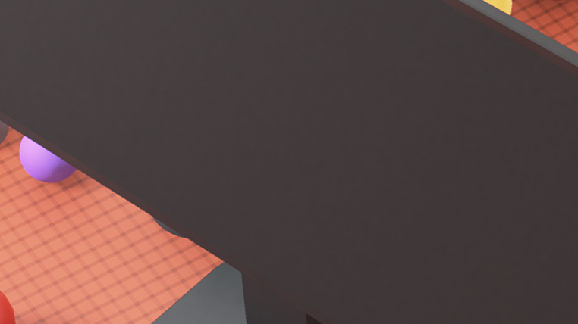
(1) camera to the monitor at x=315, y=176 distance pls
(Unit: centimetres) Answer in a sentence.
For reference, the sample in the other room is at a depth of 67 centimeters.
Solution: In camera coordinates, the monitor at x=315, y=176 has a depth of 207 centimeters.
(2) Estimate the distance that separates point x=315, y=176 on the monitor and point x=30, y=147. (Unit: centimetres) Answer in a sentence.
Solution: In the real scene, point x=315, y=176 on the monitor and point x=30, y=147 are separated by 40 centimeters, point to point.
